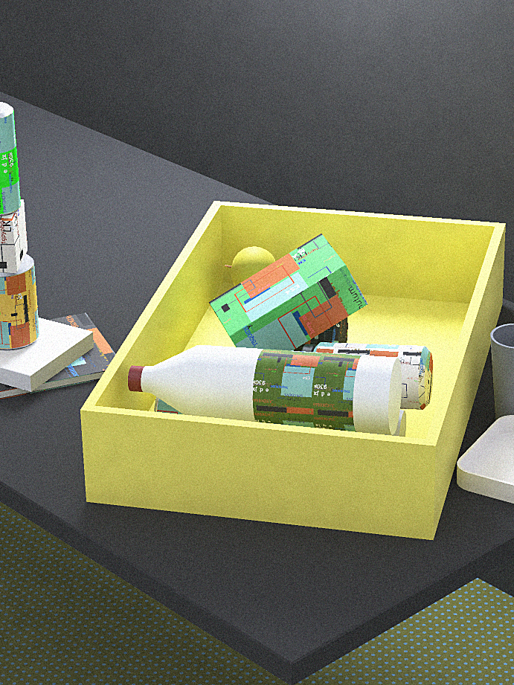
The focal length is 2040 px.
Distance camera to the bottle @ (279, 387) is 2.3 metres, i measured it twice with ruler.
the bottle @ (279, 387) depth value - 2.3 metres
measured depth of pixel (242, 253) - 2.73 metres
